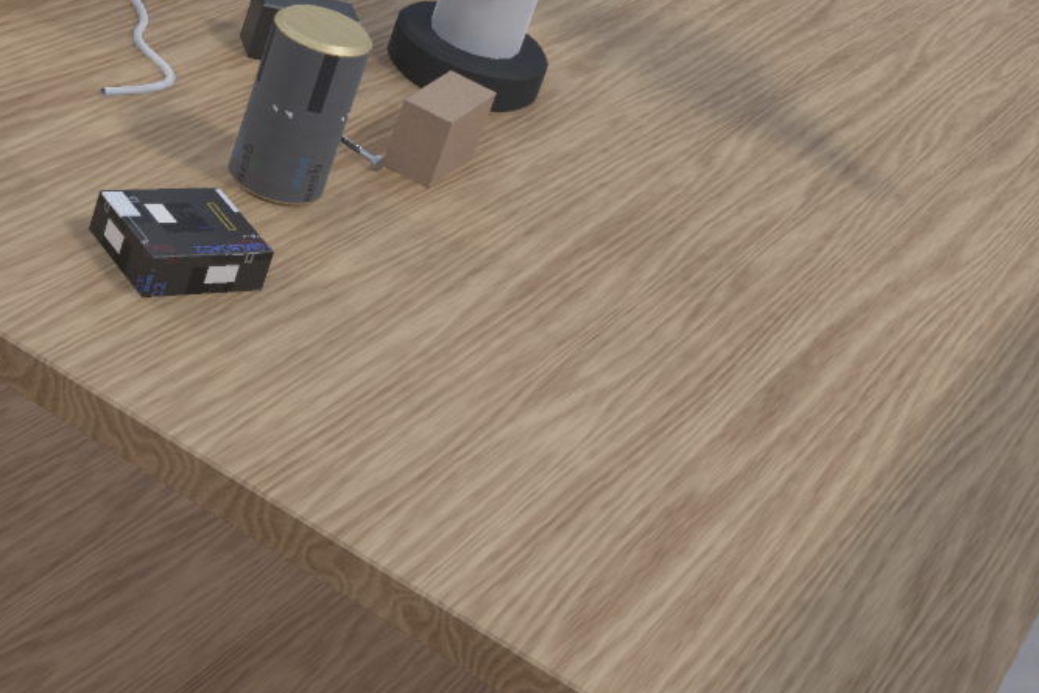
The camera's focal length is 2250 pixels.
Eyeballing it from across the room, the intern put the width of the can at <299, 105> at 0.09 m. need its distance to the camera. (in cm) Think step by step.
True size ≈ 6.4 cm
Endpoints: (253, 90), (346, 121)
Size in pixels = √((346 - 253)² + (121 - 90)²) = 98 px
Depth = focal length · true size / size in pixels = 2250 · 6.4 / 98 = 146.9 cm
